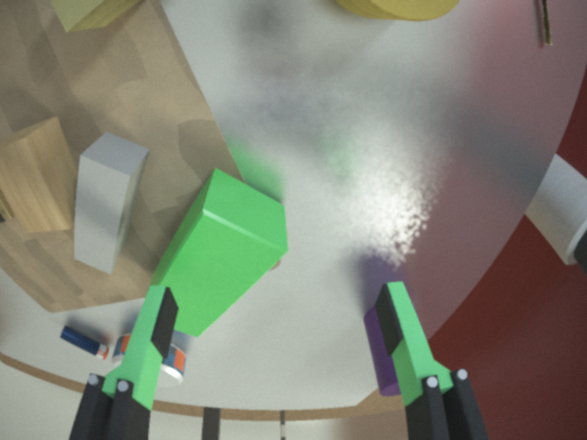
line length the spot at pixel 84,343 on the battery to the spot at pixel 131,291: 15 centimeters
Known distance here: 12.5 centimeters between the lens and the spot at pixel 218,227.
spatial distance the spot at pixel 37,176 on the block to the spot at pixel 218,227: 10.5 centimeters
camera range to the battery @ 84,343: 26 centimeters
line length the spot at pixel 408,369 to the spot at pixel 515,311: 35.5 centimeters
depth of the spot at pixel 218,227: 12.5 centimeters
